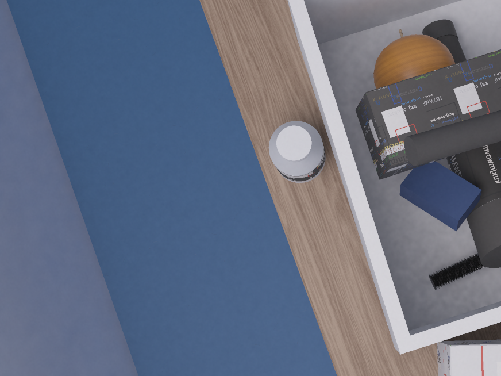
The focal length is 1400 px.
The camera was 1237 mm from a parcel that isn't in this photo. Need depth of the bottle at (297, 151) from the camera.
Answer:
Close to 1192 mm.
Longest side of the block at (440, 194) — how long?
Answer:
About 62 mm.
